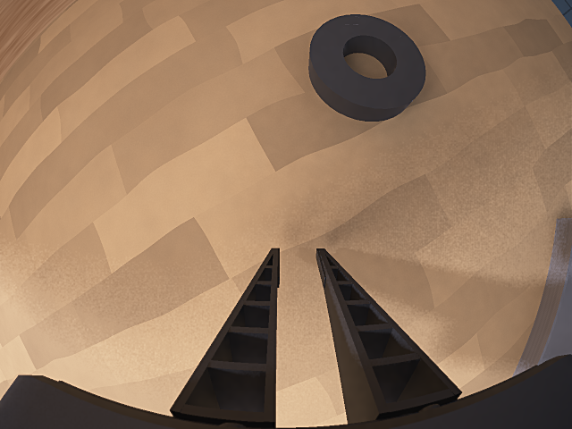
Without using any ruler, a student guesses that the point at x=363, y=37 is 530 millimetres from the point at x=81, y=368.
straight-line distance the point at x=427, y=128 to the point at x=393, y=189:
47 millimetres
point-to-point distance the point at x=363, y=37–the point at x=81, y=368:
320 millimetres
